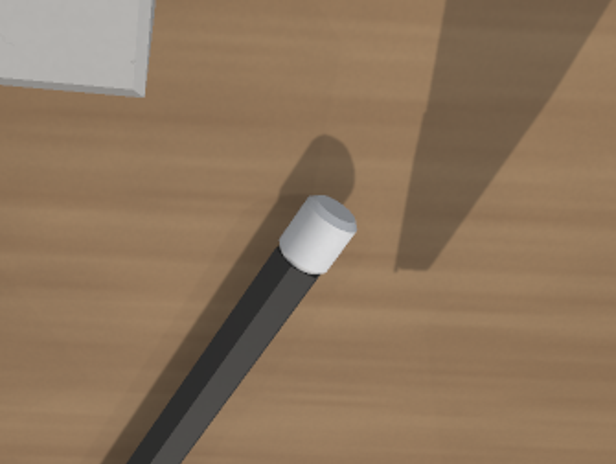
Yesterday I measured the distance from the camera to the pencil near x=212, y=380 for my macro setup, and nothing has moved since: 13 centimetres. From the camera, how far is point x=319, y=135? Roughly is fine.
12 centimetres.
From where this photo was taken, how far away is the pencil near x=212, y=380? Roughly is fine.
13 centimetres.
